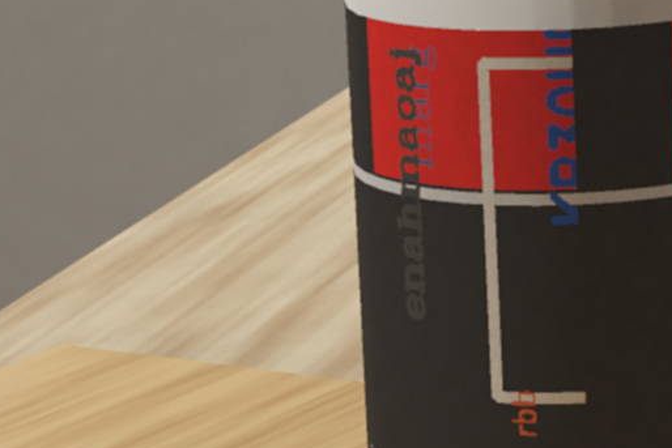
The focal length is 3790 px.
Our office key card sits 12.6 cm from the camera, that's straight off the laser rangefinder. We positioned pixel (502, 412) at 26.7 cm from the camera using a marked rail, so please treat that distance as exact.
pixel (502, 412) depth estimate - 26.7 cm
